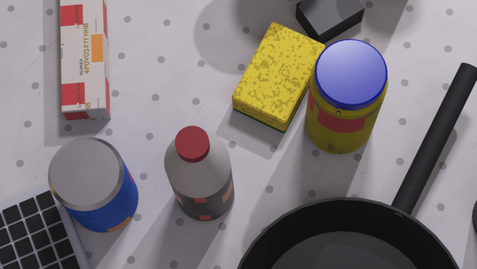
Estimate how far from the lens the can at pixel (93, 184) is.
84.3 centimeters
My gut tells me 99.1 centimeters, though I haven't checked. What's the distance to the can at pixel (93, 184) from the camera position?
84.3 centimeters
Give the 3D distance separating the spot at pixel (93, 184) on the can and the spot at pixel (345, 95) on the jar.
25.3 centimeters
